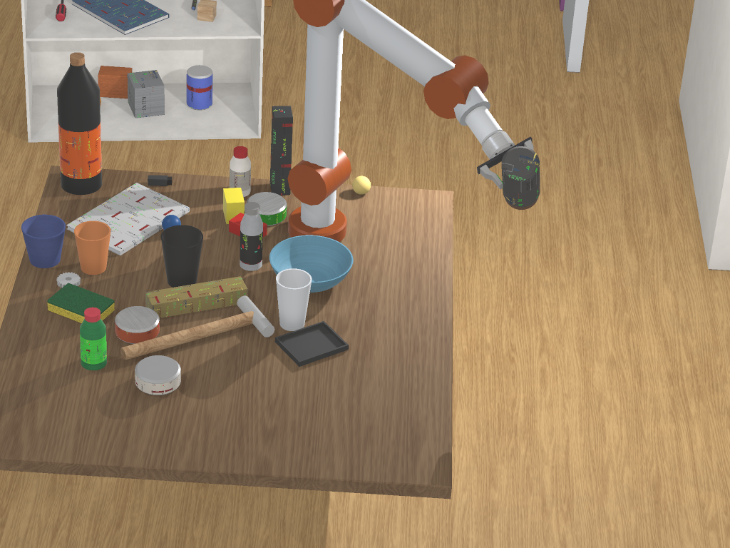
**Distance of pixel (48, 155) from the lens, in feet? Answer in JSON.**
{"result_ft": 19}

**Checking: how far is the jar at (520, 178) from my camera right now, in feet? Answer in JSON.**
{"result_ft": 13}

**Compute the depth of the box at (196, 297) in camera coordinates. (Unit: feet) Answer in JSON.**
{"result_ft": 13}

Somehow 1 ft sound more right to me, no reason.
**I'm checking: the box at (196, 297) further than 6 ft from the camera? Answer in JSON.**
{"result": true}

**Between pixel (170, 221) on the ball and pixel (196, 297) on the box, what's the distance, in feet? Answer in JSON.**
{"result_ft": 1}

